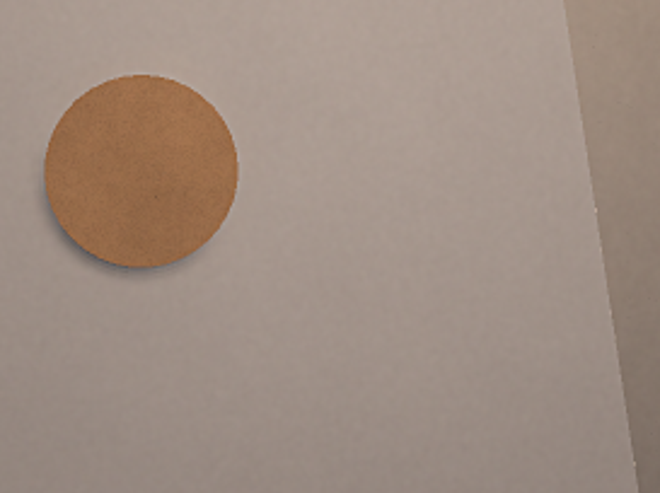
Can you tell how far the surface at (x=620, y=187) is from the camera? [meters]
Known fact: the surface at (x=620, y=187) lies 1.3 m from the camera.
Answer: 1.3 m.
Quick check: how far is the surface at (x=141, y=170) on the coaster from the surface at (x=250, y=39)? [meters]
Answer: 0.094 m.
